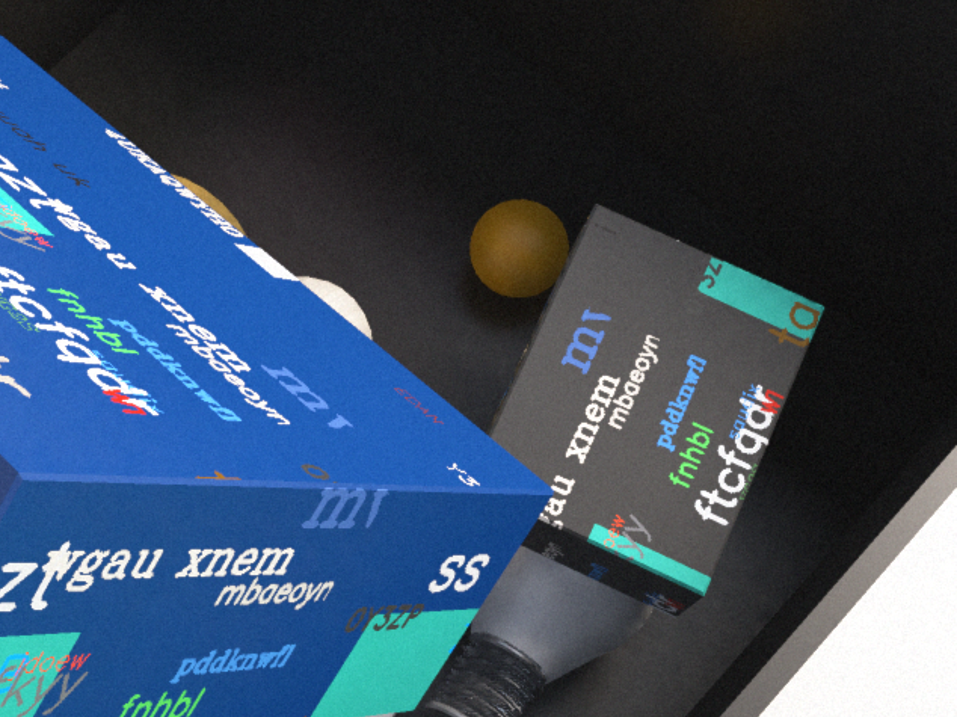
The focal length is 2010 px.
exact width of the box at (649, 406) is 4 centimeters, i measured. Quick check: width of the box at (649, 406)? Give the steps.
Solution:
True size = 4.0 cm (given)
There's nothing to calculate: the width is 4.0 cm.
